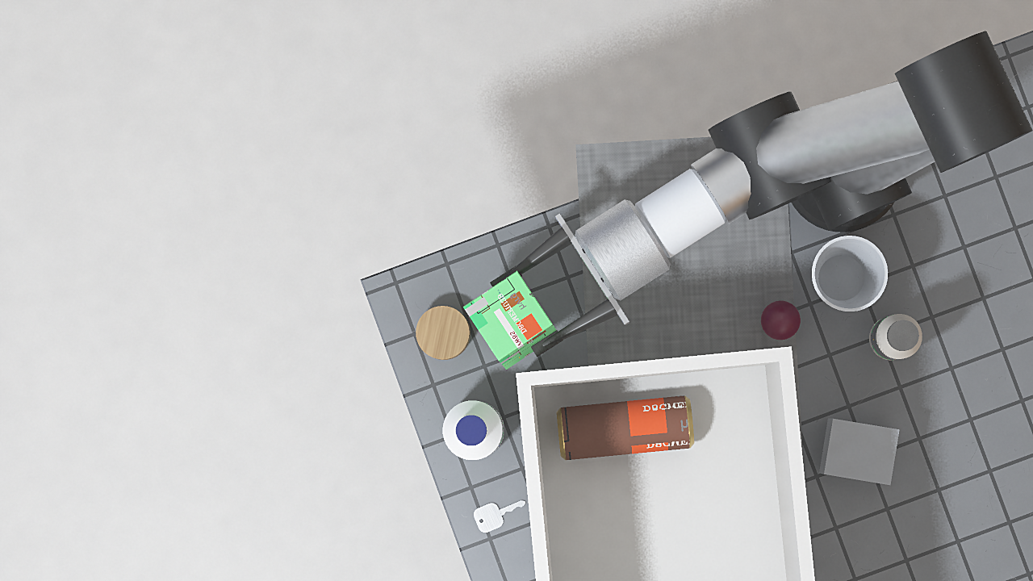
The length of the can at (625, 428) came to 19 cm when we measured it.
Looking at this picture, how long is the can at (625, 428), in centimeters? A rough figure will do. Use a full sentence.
The true length of the can at (625, 428), not its pixel size, is 19 cm.
